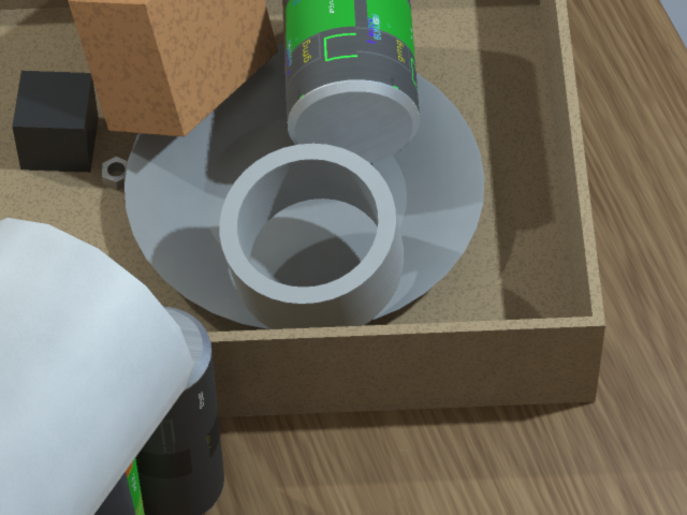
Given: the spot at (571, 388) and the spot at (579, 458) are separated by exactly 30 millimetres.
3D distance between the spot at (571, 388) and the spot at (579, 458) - 30 millimetres
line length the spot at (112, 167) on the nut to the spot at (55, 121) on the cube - 38 millimetres
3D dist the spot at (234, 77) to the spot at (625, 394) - 227 millimetres
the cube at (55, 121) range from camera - 1128 millimetres
